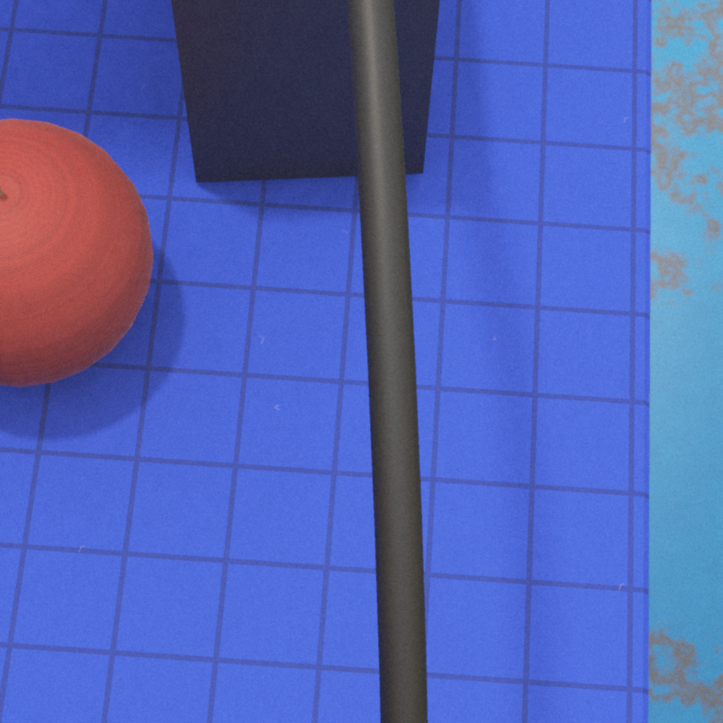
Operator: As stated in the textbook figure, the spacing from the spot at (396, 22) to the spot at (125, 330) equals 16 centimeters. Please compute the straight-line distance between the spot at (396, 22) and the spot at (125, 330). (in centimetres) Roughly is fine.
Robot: 16 centimeters
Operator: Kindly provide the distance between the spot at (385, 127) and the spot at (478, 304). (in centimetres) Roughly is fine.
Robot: 32 centimeters
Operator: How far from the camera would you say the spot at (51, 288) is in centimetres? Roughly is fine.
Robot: 67 centimeters
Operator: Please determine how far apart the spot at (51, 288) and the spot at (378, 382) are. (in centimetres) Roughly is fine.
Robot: 26 centimeters
